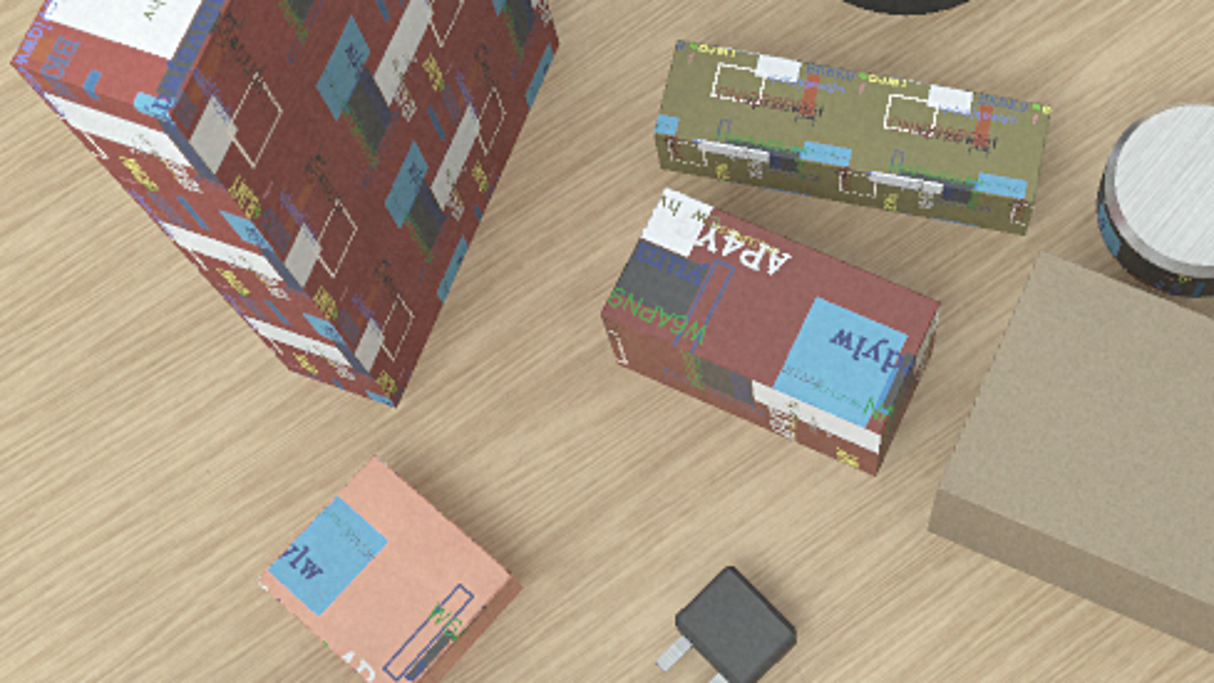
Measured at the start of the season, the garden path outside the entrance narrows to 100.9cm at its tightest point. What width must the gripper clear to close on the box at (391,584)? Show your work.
Distance from the camera ≈ 77.4 cm
Endpoints: (317, 517), (466, 652)
Span in the image = √((466 - 317)² + (652 - 517)²) = 201 px
Focal length ≈ 1840 px
Physical span = distance from the camera · span in the image / focal length = 77.4 · 201 / 1840 = 8.5 cm
